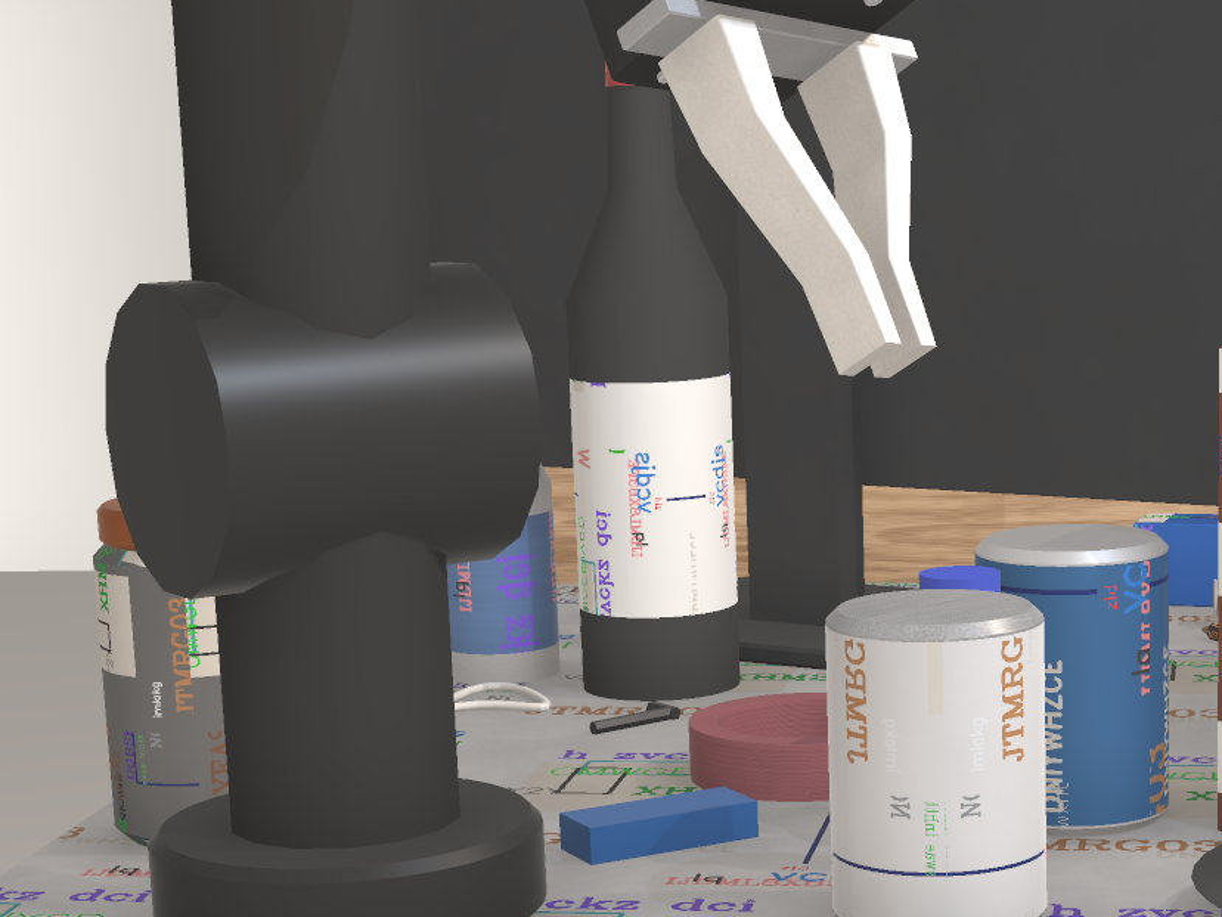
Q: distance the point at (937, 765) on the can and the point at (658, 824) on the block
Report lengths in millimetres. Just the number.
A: 173
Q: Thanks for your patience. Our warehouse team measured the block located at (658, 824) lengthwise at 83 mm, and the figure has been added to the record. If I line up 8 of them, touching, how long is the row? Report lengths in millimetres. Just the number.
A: 664
